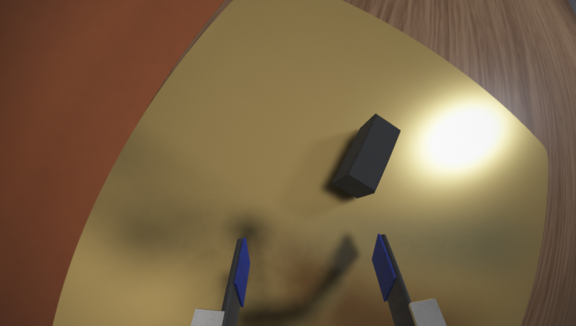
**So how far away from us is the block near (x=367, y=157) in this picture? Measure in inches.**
approximately 6.1 in

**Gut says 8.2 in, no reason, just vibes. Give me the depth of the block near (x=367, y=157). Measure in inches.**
approximately 6.1 in

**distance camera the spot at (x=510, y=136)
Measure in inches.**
approximately 8.8 in

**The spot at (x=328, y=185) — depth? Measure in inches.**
approximately 7 in

